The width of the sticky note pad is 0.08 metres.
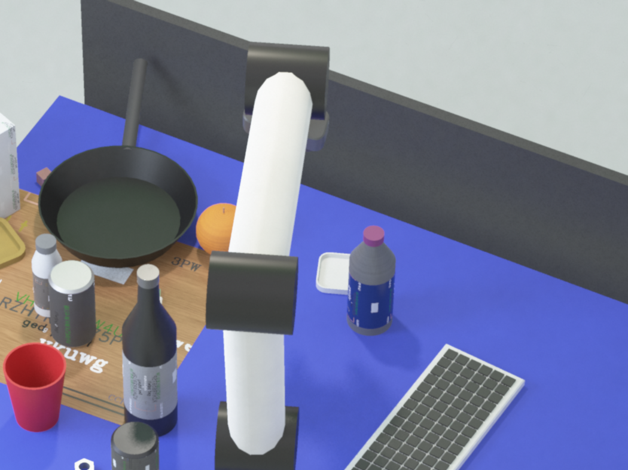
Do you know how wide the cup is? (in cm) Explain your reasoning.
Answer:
Depth: about 452.0 cm
Edges: (8, 387), (63, 387)
Size in pixels = 63 - 8 = 55 px
Focal length: about 3240 px
Physical size = depth * size in pixels / focal length = 452.0 * 55 / 3240 = 7.7 cm
